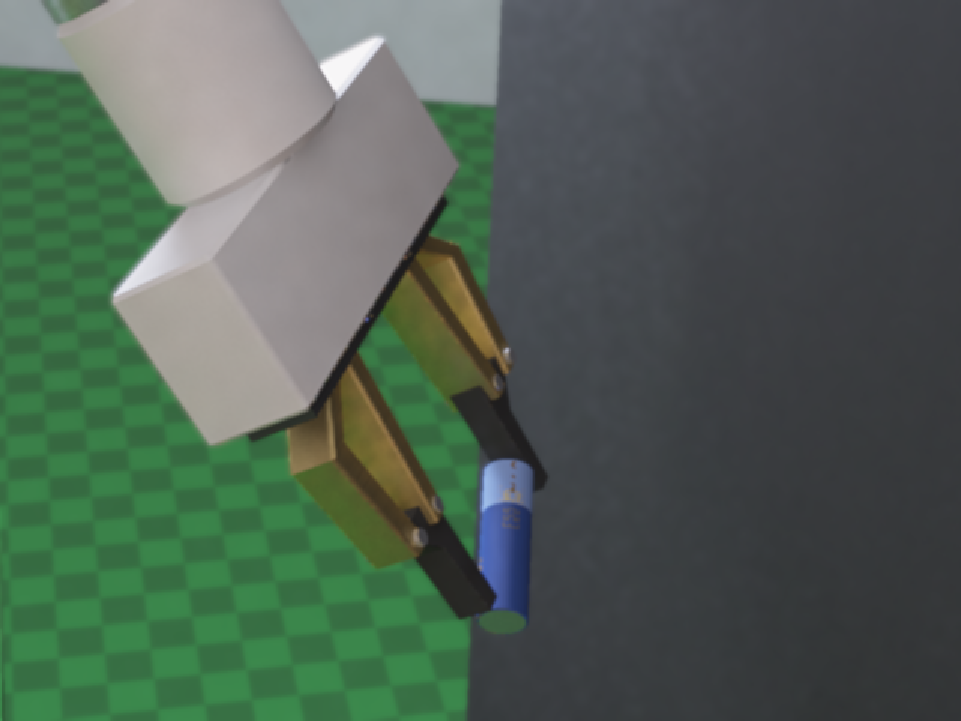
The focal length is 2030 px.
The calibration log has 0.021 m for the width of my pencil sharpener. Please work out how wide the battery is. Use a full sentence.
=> Edge to edge, the battery spans 0.014 m.
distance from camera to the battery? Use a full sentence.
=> Measured from the camera, the battery is 0.566 m away.
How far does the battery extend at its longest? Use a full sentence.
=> The true length of the battery, not its pixel size, is 0.051 m.
